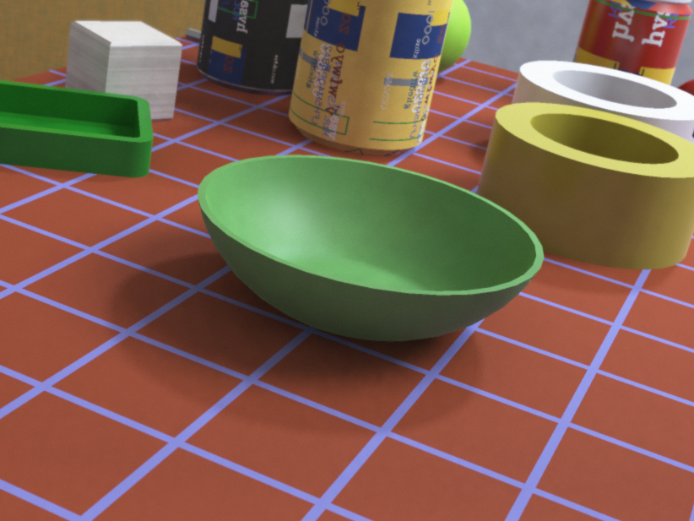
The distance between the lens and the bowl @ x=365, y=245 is 0.51 m.
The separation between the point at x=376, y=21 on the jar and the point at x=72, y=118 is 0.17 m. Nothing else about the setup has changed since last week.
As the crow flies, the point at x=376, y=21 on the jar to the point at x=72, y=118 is 0.17 m.
